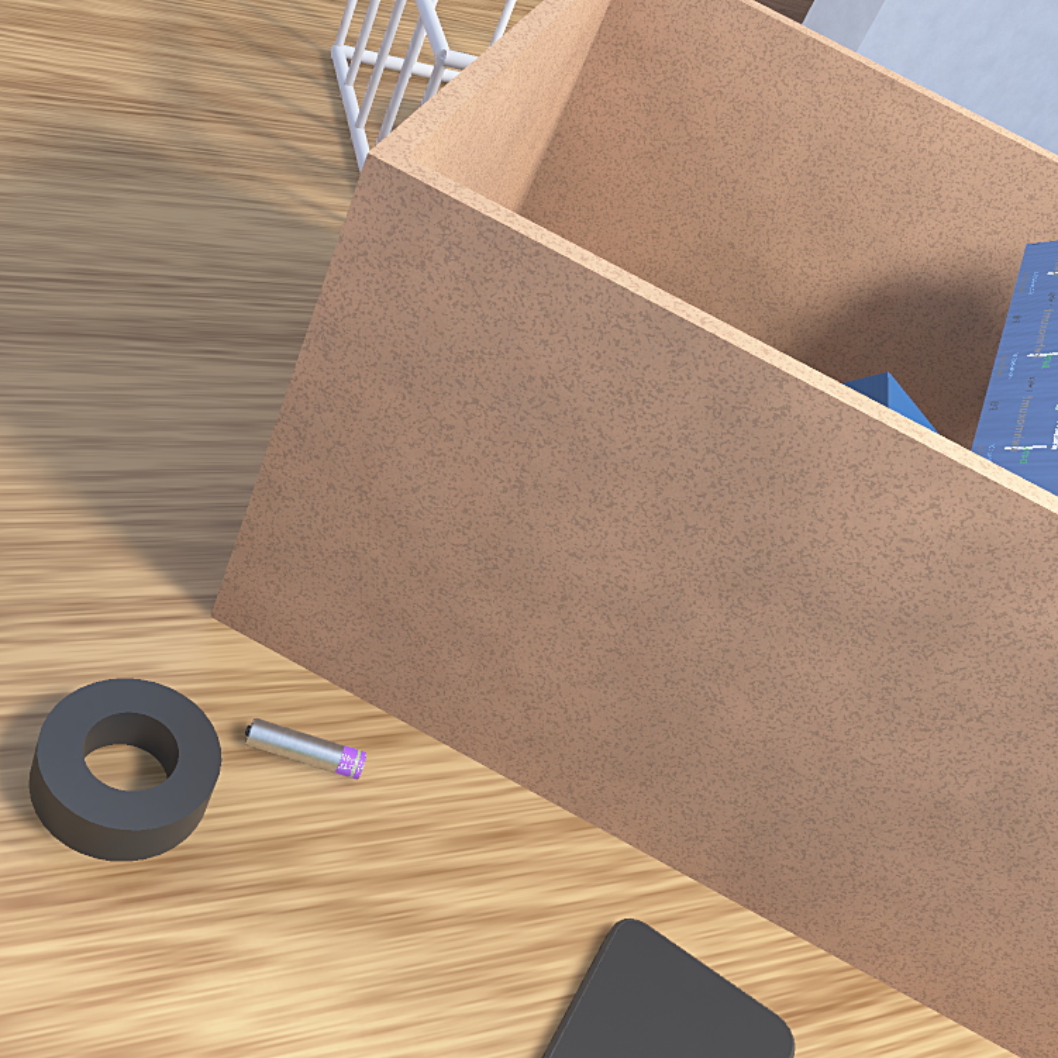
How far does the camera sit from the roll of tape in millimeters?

459 millimetres

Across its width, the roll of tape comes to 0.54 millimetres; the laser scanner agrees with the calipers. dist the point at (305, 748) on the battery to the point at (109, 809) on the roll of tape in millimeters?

80 millimetres

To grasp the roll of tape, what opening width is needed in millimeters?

It looks closer to 60 millimetres, so I'd double-check that 0.54 millimetres.

